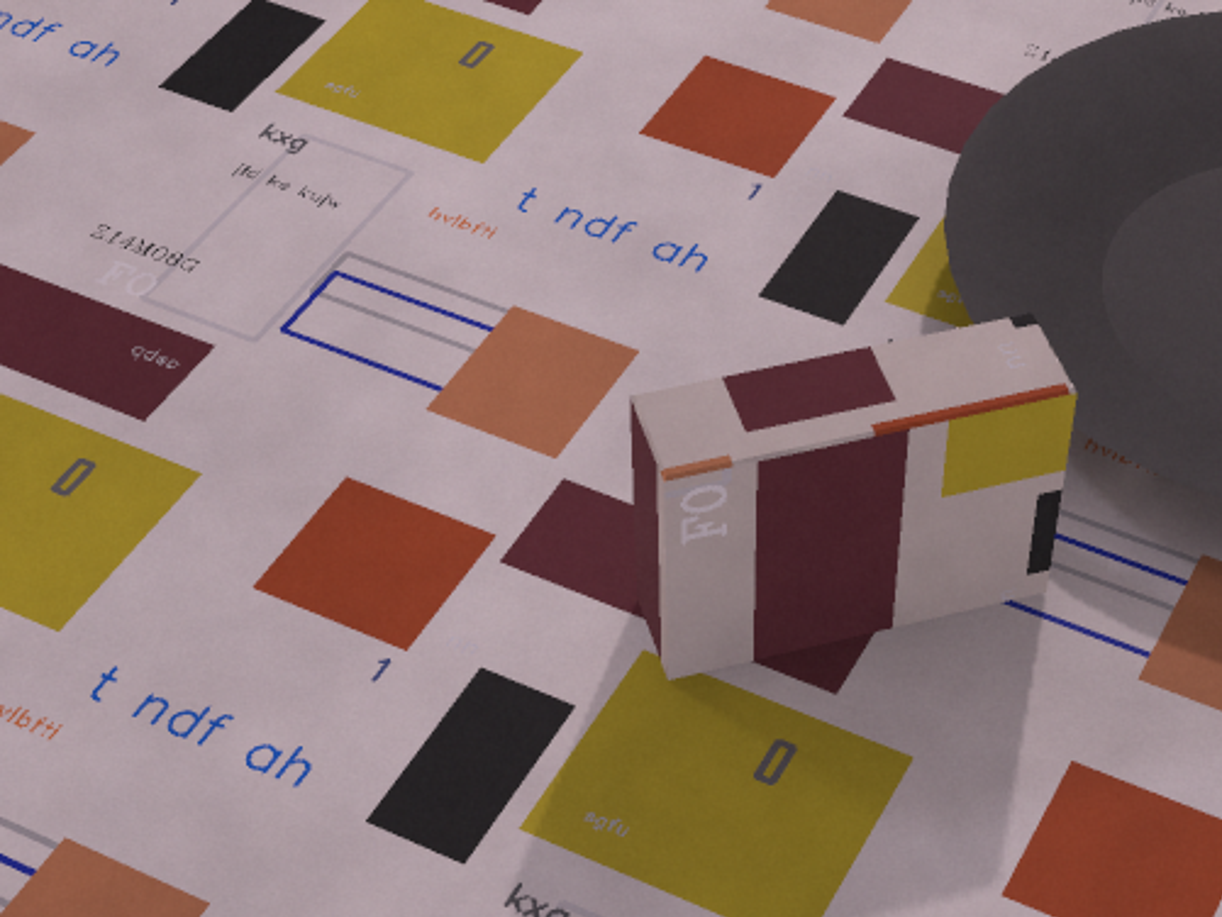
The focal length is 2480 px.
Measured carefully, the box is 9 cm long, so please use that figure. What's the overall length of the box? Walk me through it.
Actual span ≈ 9.0 cm, as given
No estimate is needed, so the answer is 9.0 cm.
